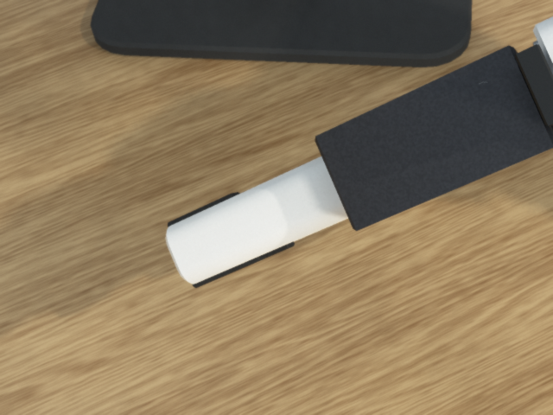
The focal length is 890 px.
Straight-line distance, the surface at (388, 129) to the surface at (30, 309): 0.233 m.
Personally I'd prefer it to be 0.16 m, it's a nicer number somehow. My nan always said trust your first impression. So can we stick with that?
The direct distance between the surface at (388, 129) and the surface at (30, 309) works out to 0.233 m.
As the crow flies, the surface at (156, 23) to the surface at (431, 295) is 0.231 m.
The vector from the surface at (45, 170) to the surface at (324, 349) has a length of 0.181 m.
